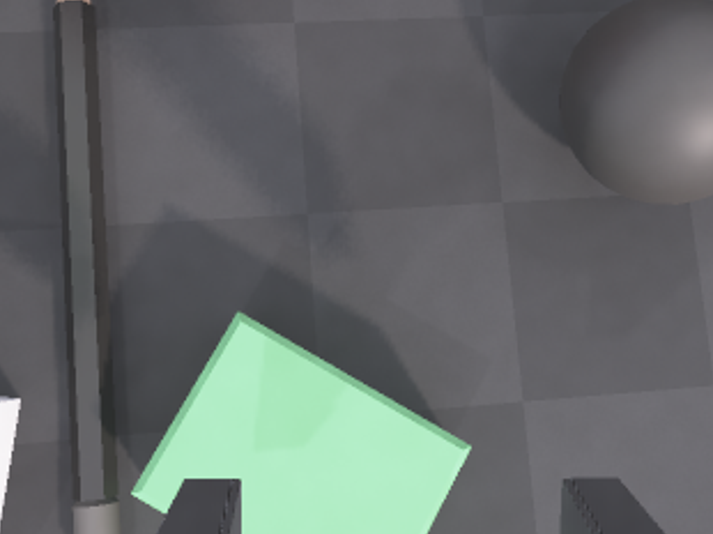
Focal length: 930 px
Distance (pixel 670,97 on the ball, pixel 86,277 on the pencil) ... 0.109 metres
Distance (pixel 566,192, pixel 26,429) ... 0.116 metres
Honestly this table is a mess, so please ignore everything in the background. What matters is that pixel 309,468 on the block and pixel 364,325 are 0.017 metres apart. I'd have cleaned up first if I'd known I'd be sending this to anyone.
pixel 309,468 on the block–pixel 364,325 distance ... 0.017 metres
